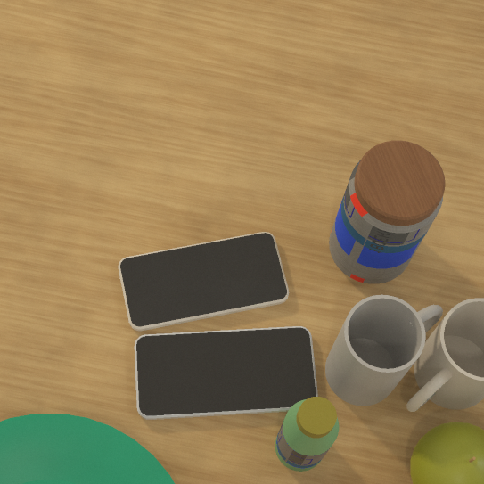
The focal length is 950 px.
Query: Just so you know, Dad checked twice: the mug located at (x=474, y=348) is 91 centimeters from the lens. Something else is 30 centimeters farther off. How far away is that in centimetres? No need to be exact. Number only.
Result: 121
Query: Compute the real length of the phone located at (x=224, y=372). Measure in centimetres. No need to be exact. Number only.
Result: 17
